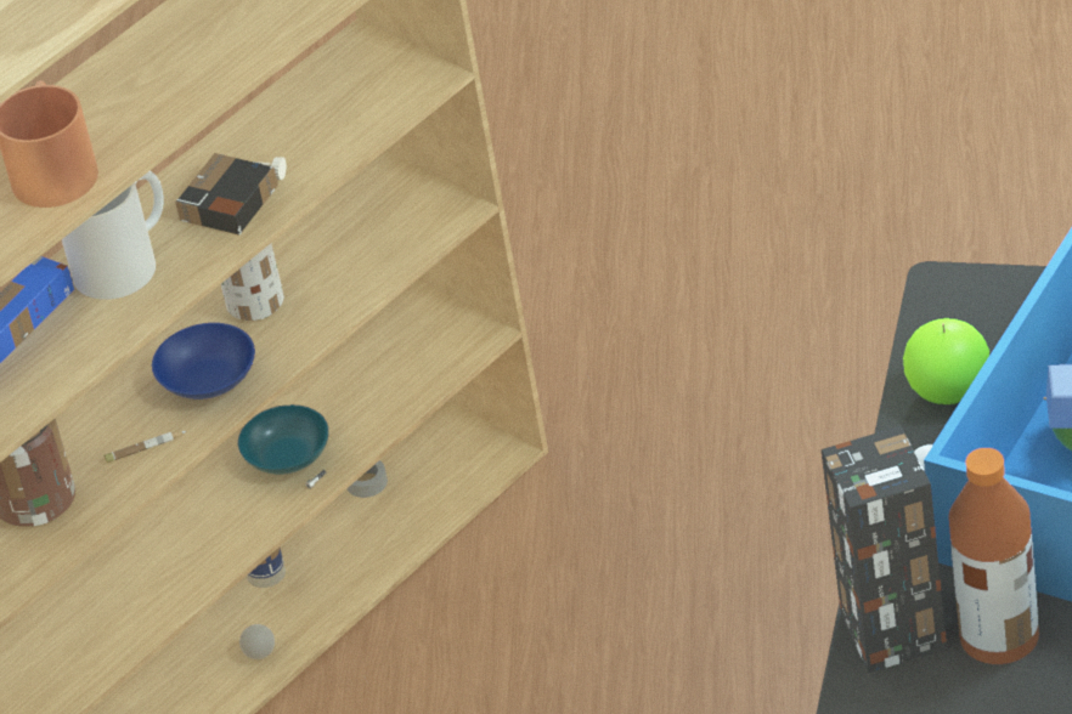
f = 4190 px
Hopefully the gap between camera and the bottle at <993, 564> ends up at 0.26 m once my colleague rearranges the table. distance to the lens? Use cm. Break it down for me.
Real span ~ 6.3 cm
Edge pixels: (953, 559), (1032, 552)
Span in pixels = sqrt((1032 - 953)**2 + (559 - 552)**2) = 79 px
Distance = focal length * real span / span in pixels = 4190 * 6.3 / 79 = 334.1 cm
